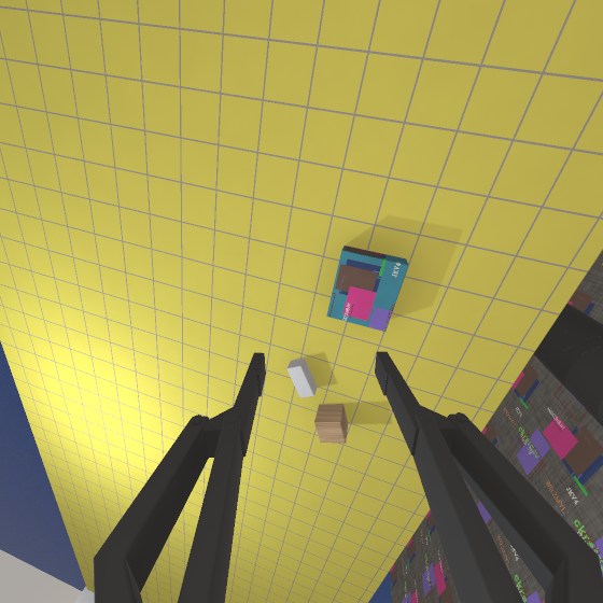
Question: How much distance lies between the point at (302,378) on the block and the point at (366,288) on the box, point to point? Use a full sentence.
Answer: The vector from the point at (302,378) on the block to the point at (366,288) on the box has a length of 16.1 centimetres.

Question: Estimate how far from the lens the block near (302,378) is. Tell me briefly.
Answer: The block near (302,378) sits 37.6 centimetres from the camera.

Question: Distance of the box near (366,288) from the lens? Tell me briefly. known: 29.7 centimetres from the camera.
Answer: The depth of the box near (366,288) is 29.7 centimetres.

